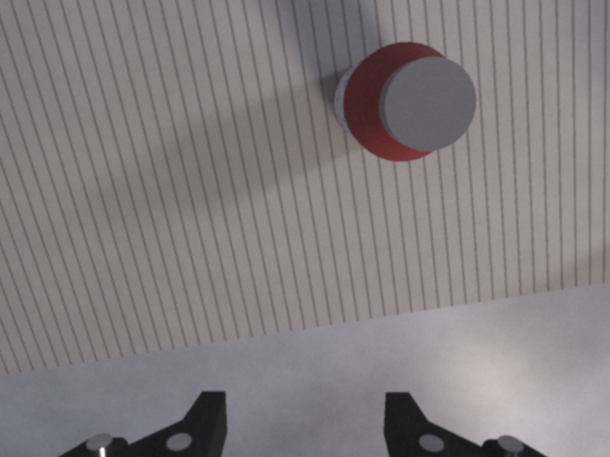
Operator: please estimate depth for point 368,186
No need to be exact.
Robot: 0.3 m
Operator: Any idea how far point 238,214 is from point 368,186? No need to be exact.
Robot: 0.09 m
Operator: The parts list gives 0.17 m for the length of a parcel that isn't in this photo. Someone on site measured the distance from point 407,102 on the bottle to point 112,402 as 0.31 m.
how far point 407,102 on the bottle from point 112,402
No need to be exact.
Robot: 0.31 m
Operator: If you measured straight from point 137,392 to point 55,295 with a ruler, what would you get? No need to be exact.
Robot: 0.09 m
